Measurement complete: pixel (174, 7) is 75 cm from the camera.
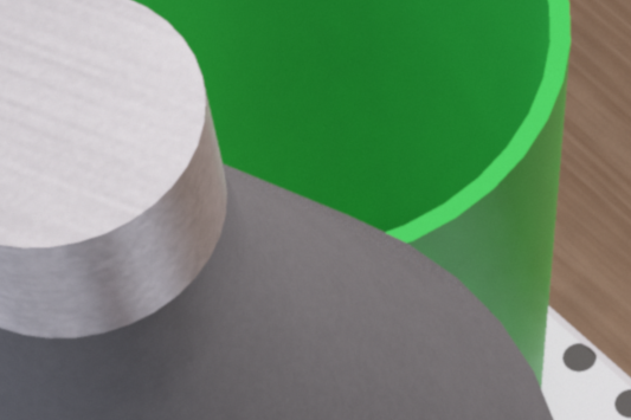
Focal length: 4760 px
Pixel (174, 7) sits 75 cm from the camera.
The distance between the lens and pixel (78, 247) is 44.5 cm.
